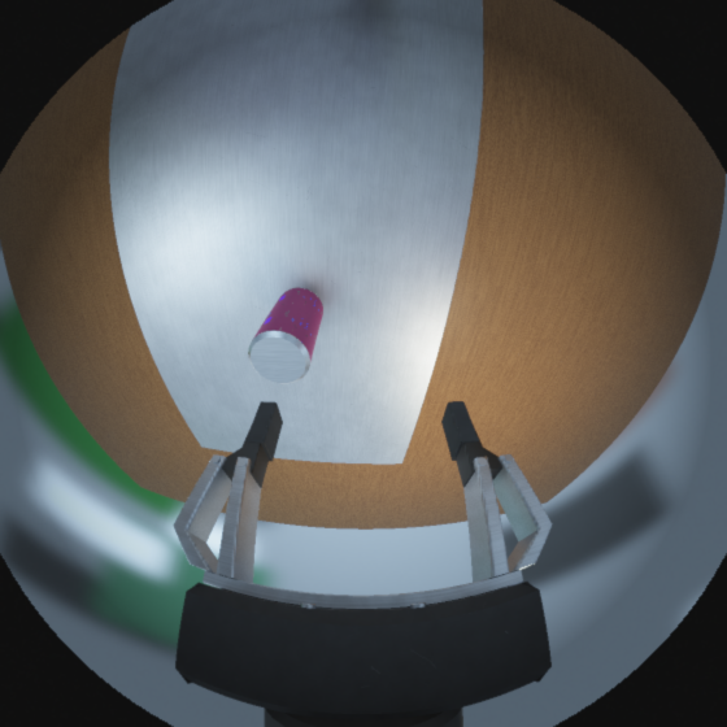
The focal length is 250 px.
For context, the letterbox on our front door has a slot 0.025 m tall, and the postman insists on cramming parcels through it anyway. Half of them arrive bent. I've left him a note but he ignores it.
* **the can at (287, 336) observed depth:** 0.23 m
